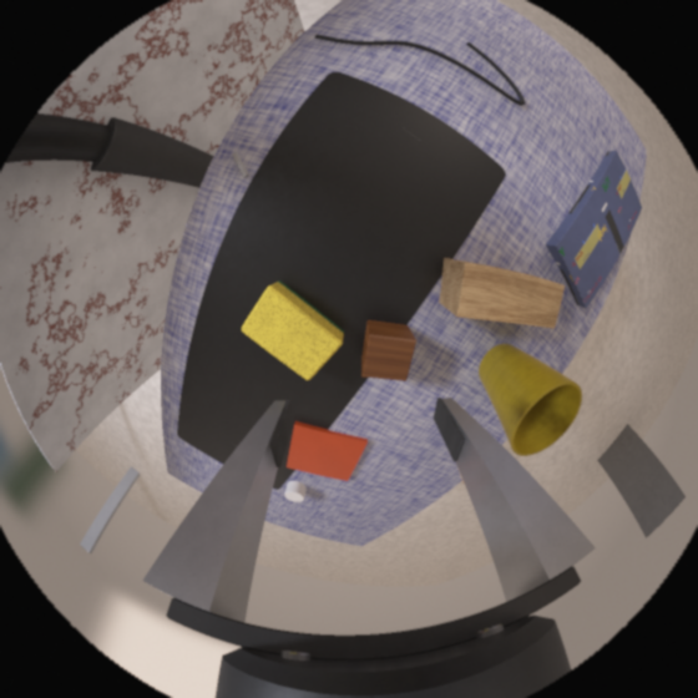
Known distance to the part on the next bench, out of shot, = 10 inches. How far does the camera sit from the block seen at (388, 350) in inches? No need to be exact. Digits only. 8
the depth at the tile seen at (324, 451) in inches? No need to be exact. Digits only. 13
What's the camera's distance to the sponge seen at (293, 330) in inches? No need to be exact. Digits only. 9
